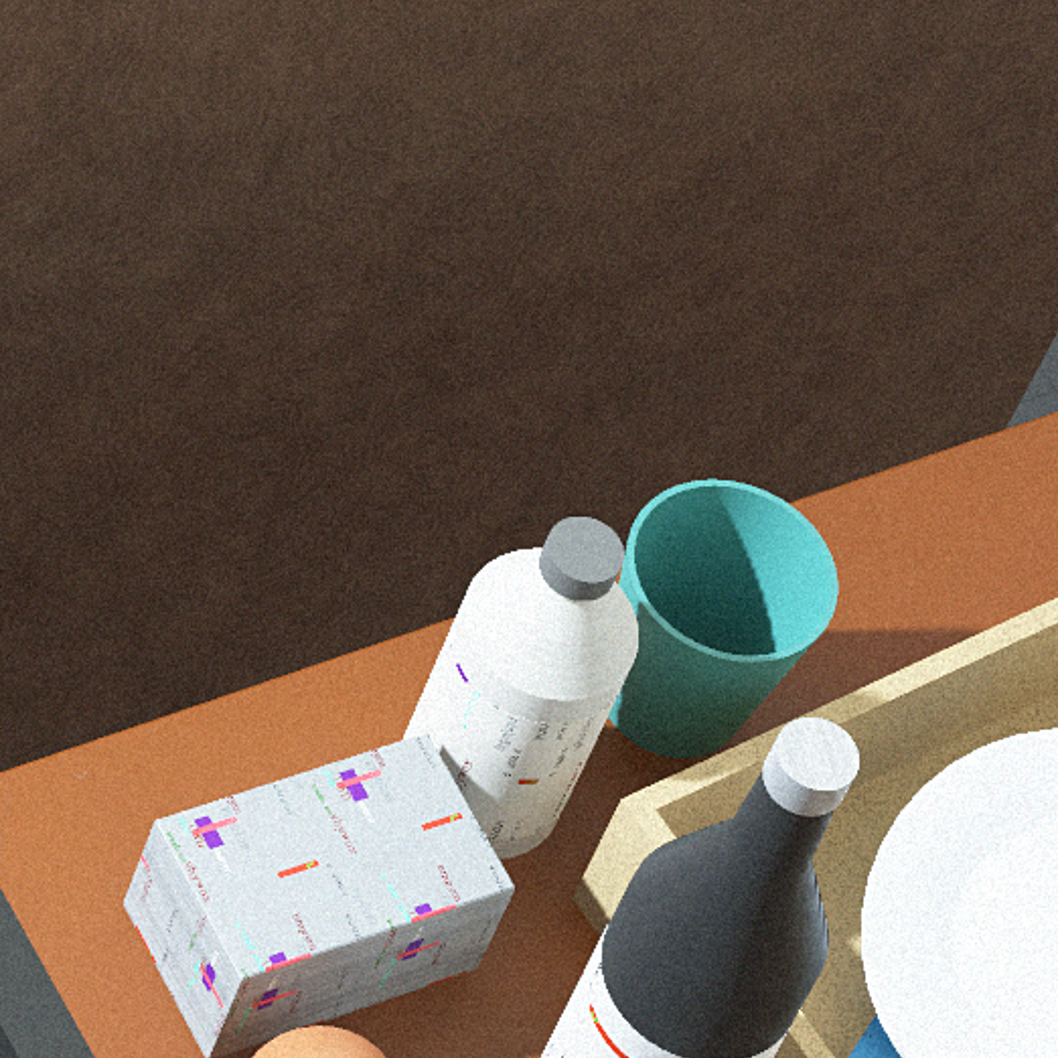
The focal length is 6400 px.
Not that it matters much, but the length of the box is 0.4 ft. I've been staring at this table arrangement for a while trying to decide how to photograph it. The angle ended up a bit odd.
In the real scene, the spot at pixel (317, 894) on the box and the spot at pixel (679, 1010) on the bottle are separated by 0.6 ft, point to point.
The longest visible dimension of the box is 0.4 ft.
